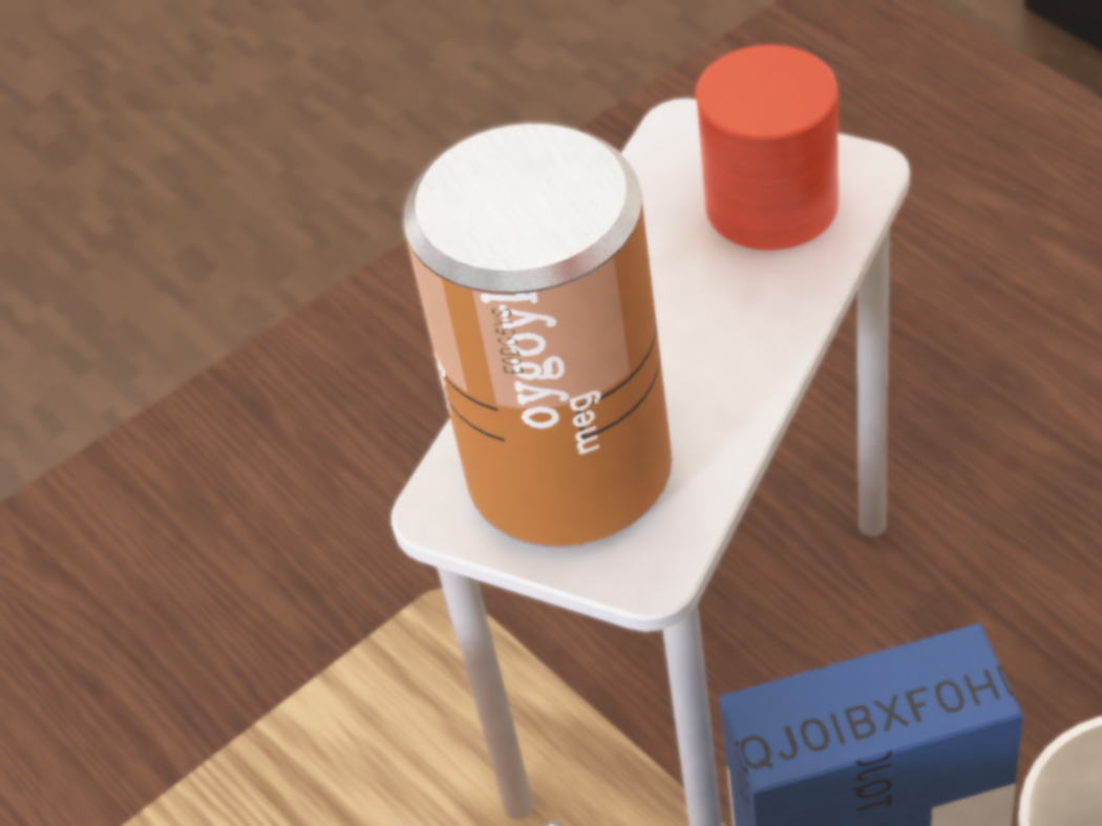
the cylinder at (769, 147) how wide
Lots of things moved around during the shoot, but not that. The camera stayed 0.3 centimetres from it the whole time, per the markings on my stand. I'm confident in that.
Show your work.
0.3 centimetres can't be right, so I'll go by the picture.
Depth ≈ 68.3 cm
Endpoints: (700, 149), (838, 146)
Apparent span = √((838 - 700)² + (149 - 146)²) = 138 px
Focal length ≈ 2020 px
Real span = depth · apparent span / focal length = 68.3 · 138 / 2020 = 4.7 cm
